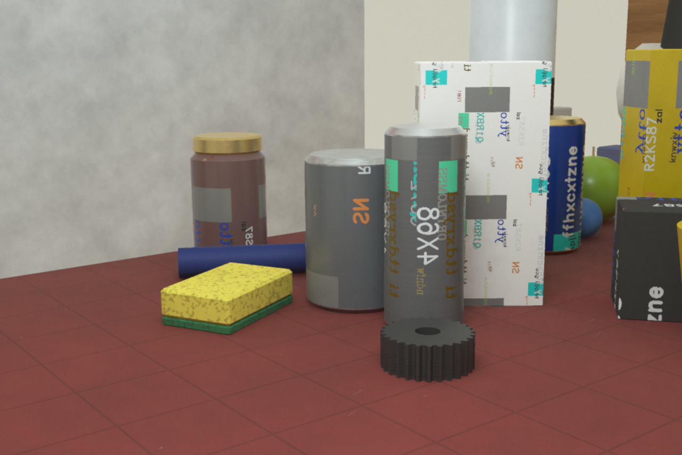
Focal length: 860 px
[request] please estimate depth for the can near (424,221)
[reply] 543 mm or so.
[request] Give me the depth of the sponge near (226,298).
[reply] Estimated at 562 mm.
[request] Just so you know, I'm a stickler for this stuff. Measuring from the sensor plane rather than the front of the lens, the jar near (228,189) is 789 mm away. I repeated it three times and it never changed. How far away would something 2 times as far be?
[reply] That comes to 1578 mm.
